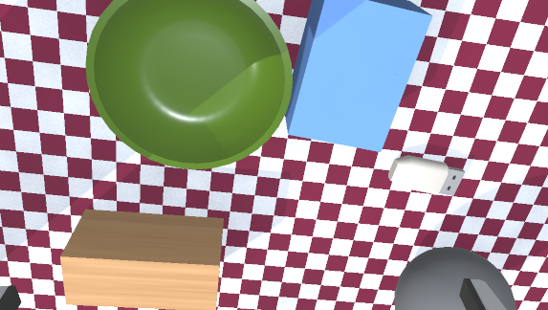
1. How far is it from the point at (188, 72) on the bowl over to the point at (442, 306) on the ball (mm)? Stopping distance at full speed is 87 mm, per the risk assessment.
152
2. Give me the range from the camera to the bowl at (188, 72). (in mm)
195
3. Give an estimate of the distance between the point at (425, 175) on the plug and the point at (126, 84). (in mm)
140
